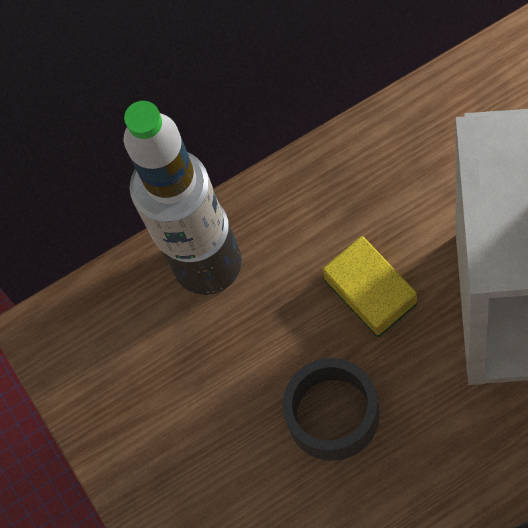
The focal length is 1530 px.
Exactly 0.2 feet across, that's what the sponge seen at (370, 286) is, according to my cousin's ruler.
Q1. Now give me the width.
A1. Using the given value, 0.2 feet.

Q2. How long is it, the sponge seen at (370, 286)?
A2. 0.3 feet end to end.

